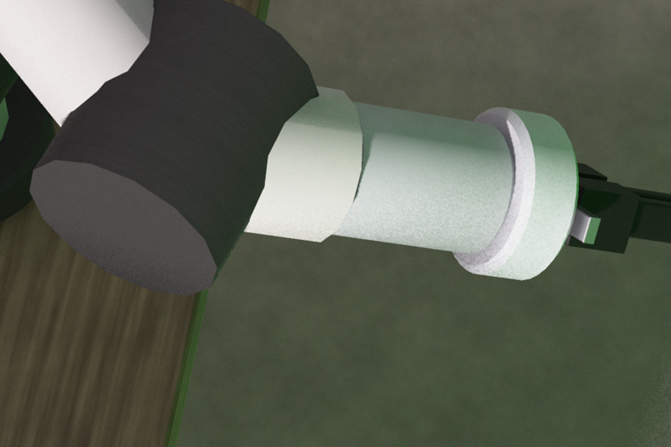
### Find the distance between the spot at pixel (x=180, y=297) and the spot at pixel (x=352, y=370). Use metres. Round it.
That's roughly 1 metre.

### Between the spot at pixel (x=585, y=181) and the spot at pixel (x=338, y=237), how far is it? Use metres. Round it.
About 1.4 metres, straight-line.

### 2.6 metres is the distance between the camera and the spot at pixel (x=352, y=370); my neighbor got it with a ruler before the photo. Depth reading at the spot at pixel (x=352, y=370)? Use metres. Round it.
The depth is 2.6 metres.

